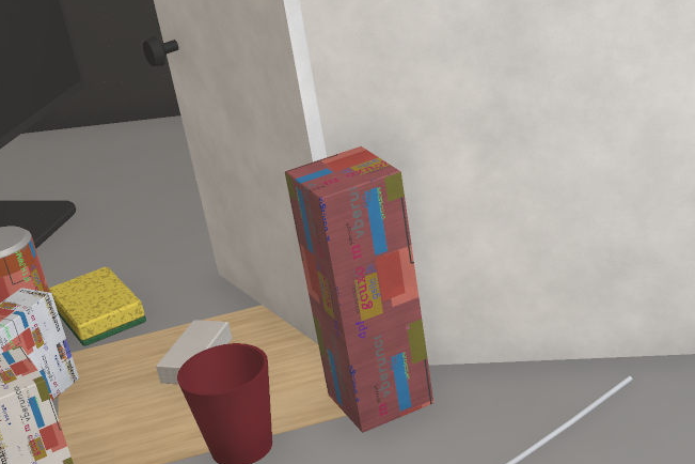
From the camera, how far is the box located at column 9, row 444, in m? 0.836 meters
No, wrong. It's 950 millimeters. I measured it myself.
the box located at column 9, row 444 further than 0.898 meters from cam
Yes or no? yes
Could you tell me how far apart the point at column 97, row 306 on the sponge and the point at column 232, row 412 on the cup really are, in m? 0.359 meters
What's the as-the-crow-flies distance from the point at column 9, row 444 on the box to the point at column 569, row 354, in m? 0.523 meters
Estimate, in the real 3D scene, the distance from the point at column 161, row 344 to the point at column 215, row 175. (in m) 0.194 meters
